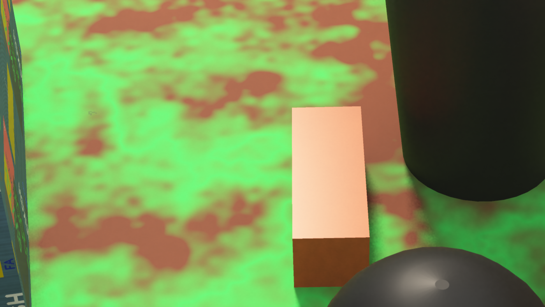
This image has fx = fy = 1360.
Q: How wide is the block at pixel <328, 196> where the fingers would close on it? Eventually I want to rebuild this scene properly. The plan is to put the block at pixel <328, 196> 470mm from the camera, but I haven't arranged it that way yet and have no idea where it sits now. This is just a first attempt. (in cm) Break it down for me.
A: Depth ~ 42.6 cm
Endpoints: (292, 197), (366, 196)
Apparent span = sqrt((366 - 292)**2 + (197 - 196)**2) = 74 px
True span = depth * apparent span / focal length = 42.6 * 74 / 1360 = 2.3 cm
